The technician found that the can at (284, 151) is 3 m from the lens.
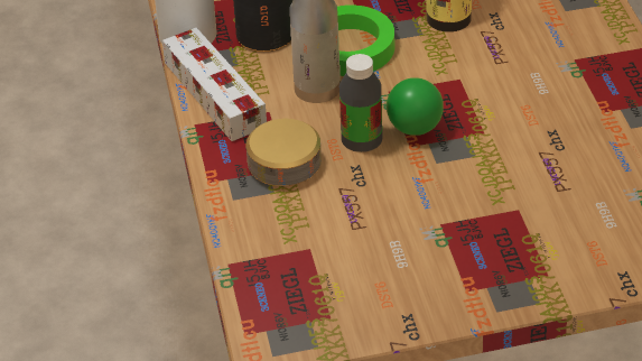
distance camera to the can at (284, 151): 3 m
